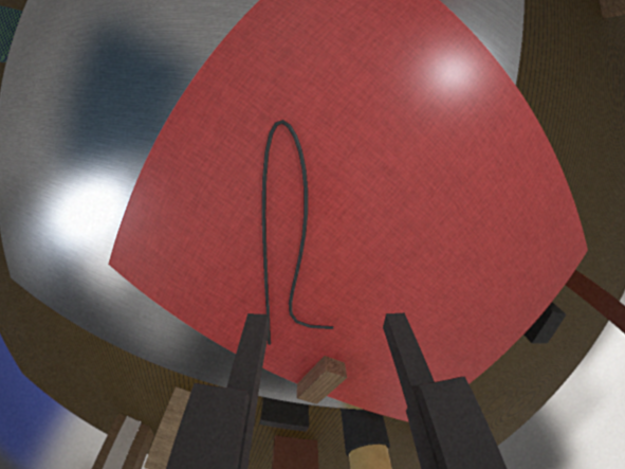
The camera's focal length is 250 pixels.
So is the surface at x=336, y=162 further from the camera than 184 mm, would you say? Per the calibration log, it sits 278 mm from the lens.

yes

